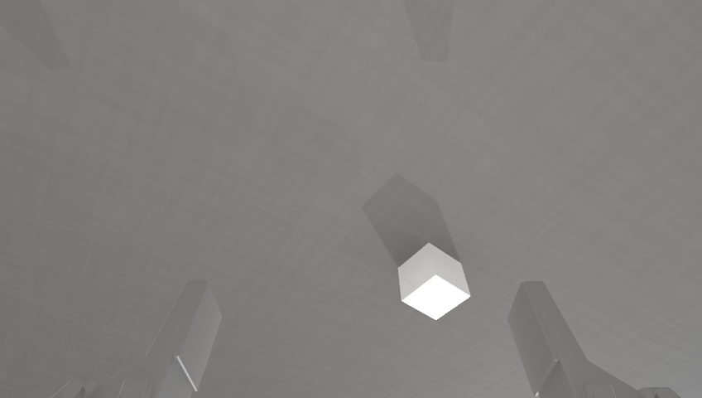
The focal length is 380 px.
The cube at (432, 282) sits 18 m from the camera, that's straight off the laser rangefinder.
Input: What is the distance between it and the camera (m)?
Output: Roughly 0.155 m. The 18 m figure must have the wrong number or unit.
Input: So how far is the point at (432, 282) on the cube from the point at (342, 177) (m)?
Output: 0.056 m.
